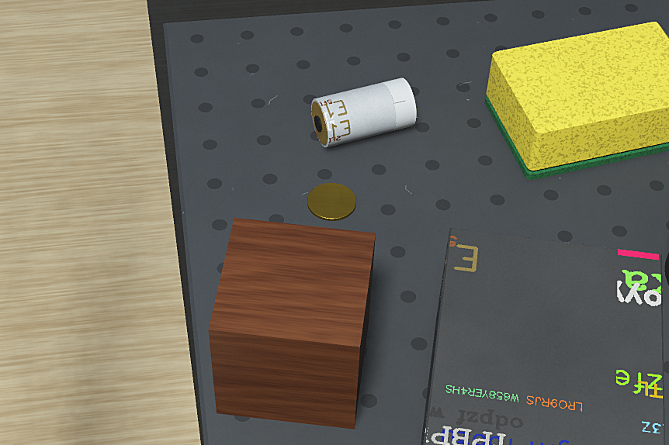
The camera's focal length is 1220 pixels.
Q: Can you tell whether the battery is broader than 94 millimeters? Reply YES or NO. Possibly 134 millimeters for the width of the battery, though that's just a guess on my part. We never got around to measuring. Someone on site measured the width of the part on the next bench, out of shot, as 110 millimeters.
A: NO.
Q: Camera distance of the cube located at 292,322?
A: About 500 millimeters.
